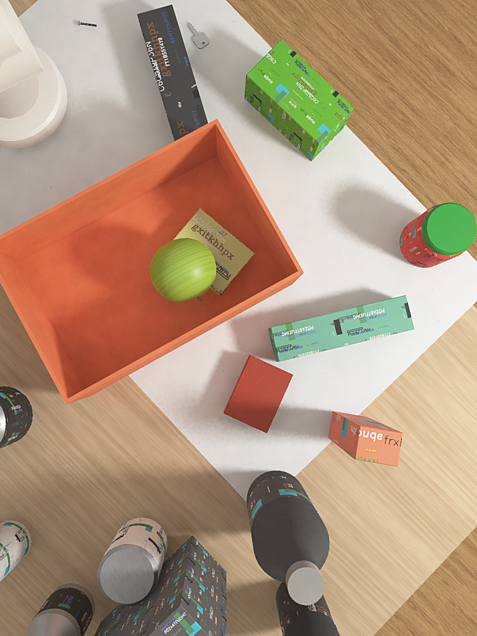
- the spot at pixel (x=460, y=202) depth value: 68 in.
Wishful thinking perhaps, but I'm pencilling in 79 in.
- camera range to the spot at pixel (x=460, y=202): 68 in.
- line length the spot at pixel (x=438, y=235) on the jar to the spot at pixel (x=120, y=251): 16 in.
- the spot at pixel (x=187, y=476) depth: 32 in.
